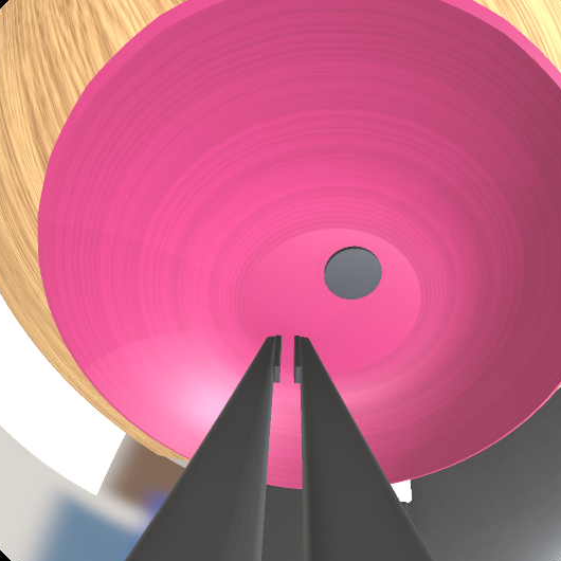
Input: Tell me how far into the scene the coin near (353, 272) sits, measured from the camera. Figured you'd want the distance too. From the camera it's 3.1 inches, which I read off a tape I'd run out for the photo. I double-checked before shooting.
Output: 3.1 inches
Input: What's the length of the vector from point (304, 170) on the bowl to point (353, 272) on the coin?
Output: 1.5 inches
